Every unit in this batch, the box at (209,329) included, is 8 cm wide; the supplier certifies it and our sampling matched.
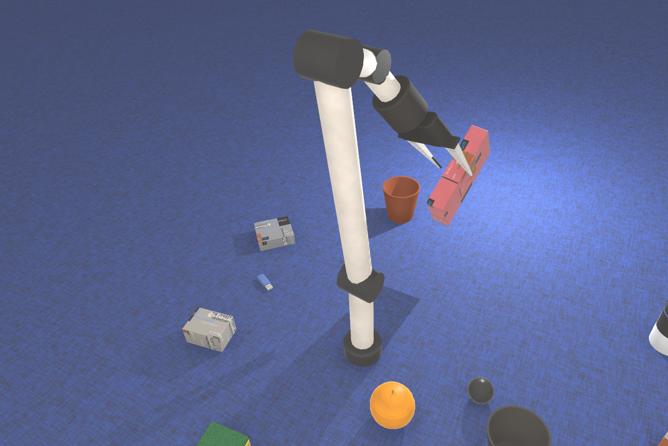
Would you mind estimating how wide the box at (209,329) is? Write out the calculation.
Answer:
Actual size ≈ 8.0 cm, as given
No estimate is needed, so the answer is 8.0 cm.
